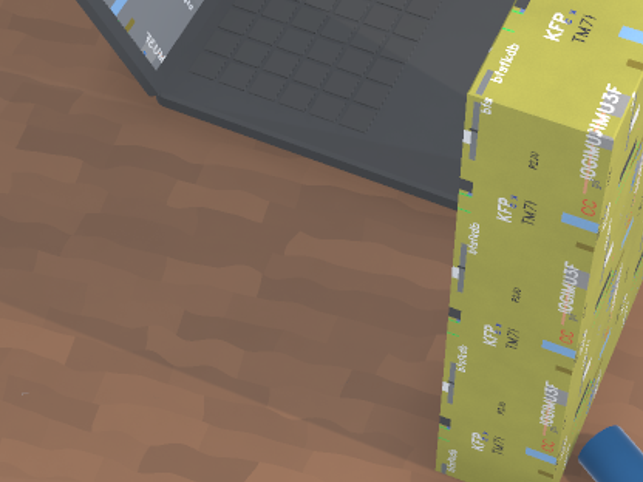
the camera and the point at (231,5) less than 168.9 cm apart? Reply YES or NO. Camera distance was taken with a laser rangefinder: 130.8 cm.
YES.
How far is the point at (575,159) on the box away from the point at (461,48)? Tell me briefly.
I get 43.9 cm.
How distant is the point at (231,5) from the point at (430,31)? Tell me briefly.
I get 13.4 cm.
